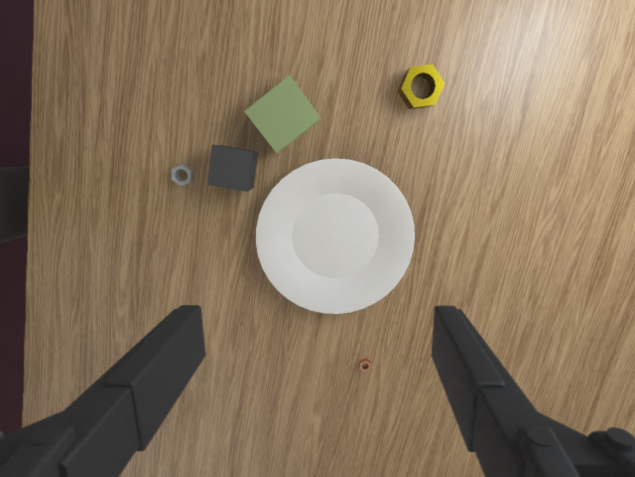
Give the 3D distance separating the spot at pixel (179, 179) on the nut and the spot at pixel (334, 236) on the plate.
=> 17.4 cm.
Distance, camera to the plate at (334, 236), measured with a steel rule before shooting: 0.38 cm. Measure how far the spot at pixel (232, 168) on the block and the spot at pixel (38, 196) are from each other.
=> 21.3 cm.
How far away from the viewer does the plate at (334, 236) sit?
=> That 0.38 cm doesn't fit this picture. I'd estimate 43 cm.
